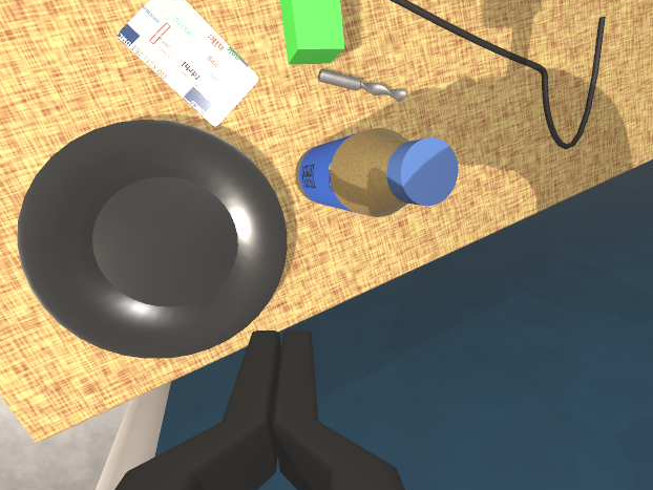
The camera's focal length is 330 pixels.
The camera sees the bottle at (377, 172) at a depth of 16.5 centimetres.
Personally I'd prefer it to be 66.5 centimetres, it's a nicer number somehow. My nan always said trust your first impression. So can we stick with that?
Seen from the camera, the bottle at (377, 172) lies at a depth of 16.5 centimetres.
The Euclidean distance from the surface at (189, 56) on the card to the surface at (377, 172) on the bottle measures 18.6 centimetres.
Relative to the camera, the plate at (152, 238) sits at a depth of 26.2 centimetres.
